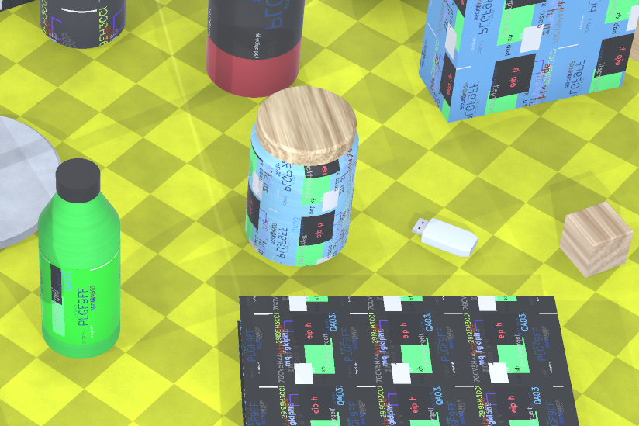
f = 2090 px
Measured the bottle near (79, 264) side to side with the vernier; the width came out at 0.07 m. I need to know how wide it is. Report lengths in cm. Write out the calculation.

Physical size = 7.0 cm, as given
So the width is 7.0 cm.
